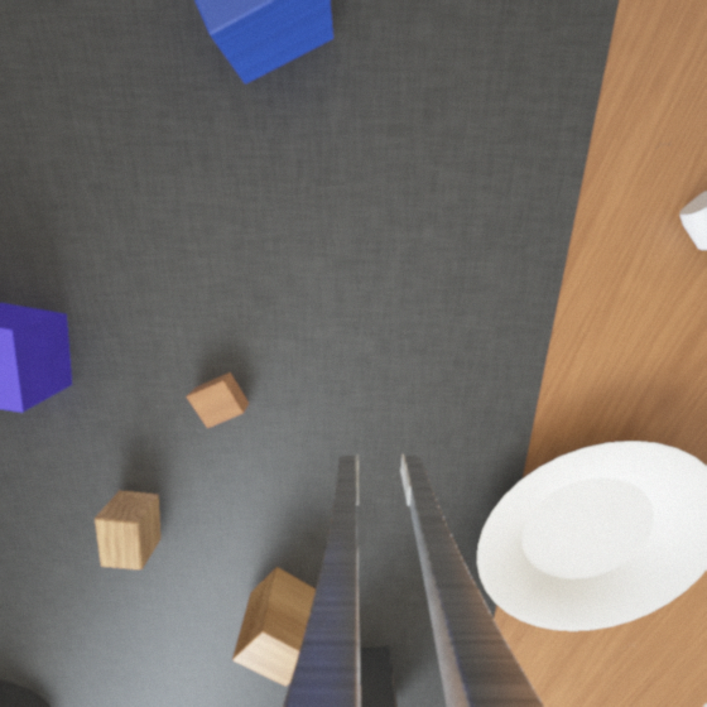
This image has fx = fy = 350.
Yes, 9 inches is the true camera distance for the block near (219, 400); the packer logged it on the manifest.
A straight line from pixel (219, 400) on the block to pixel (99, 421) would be 4 inches long.
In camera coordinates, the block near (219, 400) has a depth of 9 inches.
